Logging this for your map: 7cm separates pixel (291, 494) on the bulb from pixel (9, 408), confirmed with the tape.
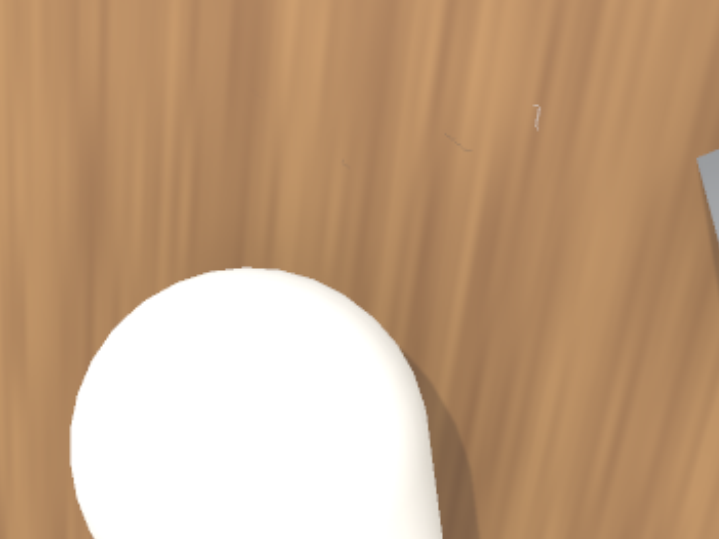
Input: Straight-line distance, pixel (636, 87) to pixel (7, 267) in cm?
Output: 8.7 centimeters.
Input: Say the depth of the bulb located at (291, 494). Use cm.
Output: 11.7 centimeters.
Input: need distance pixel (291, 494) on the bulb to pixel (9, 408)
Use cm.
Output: 7 centimeters.
